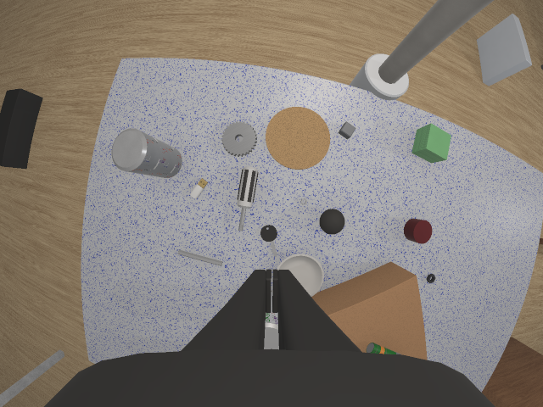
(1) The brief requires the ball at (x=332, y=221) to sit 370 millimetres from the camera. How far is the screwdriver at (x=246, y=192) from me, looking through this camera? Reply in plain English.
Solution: Roughly 372 millimetres from the viewpoint.
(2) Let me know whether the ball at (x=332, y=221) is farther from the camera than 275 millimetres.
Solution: yes
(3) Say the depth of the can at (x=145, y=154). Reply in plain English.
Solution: It's roughly 264 millimetres from the lens.
